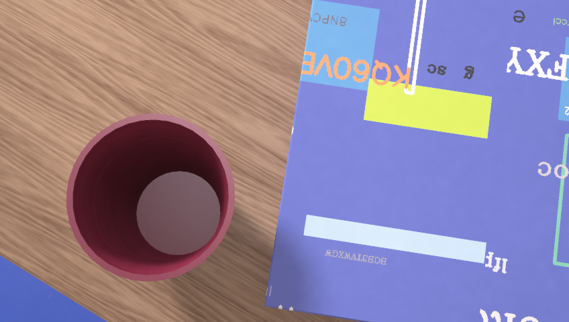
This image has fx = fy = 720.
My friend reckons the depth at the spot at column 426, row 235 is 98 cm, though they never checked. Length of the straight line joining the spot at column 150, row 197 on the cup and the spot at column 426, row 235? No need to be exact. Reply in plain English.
Straight-line distance, the spot at column 150, row 197 on the cup to the spot at column 426, row 235: 16 cm.
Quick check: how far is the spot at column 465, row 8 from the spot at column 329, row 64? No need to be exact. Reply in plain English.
Between the spot at column 465, row 8 and the spot at column 329, row 64, the distance is 8 cm.
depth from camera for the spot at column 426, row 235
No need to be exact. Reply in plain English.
The depth of the spot at column 426, row 235 is 38 cm.
